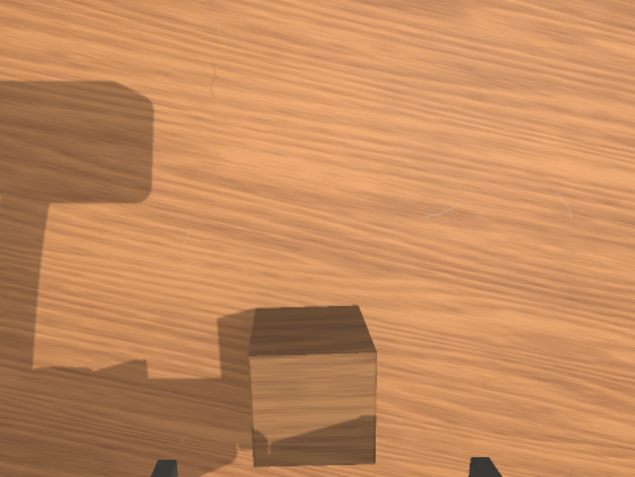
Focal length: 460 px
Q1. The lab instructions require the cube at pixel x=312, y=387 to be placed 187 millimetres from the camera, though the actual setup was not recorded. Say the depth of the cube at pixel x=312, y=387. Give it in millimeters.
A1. The distance from the camera to the cube at pixel x=312, y=387 is 150 millimetres.

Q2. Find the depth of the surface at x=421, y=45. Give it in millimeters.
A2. The camera is separated from the surface at x=421, y=45 by 167 millimetres.

